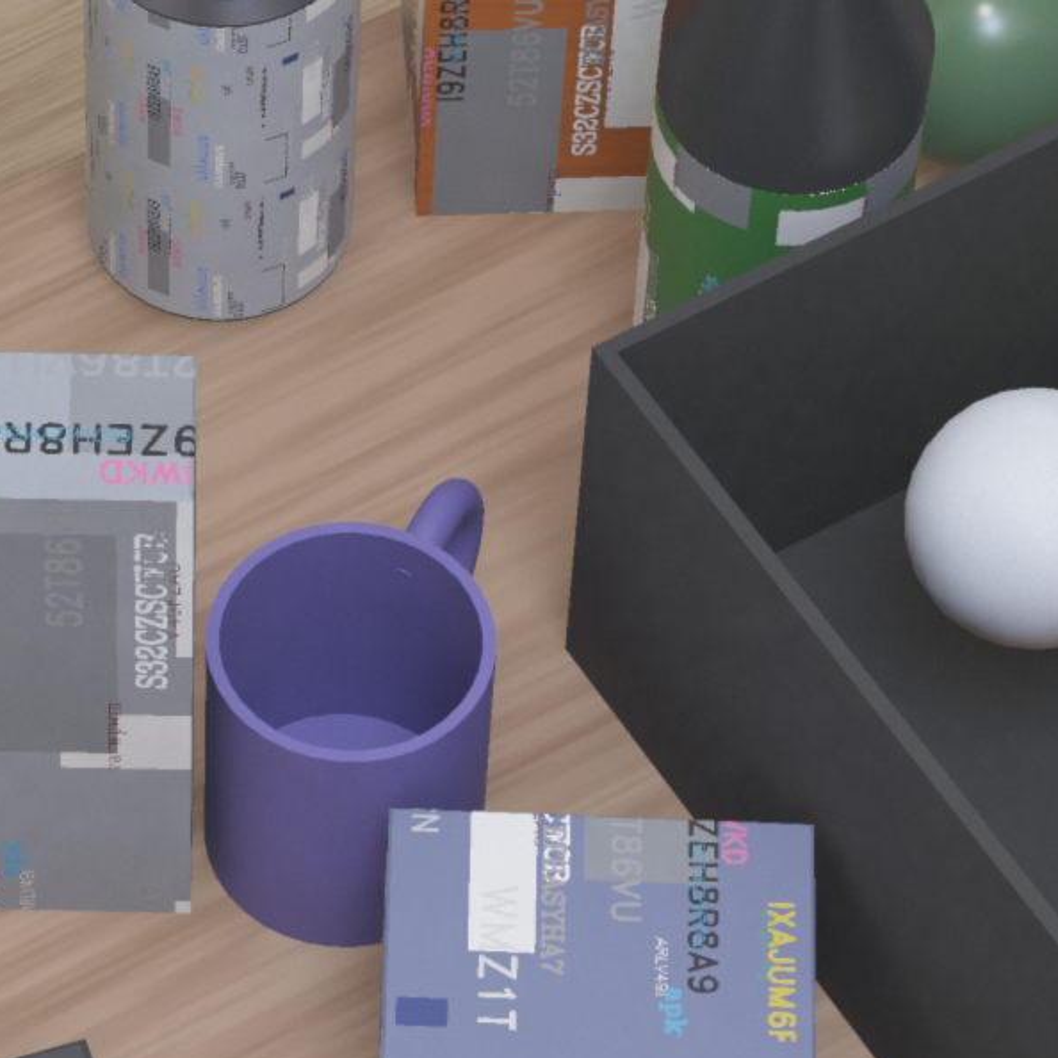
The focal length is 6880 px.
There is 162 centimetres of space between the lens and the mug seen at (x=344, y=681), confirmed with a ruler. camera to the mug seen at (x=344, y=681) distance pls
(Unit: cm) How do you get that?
Distance from the camera = 162.0 cm (given)
Answer: 162.0 cm
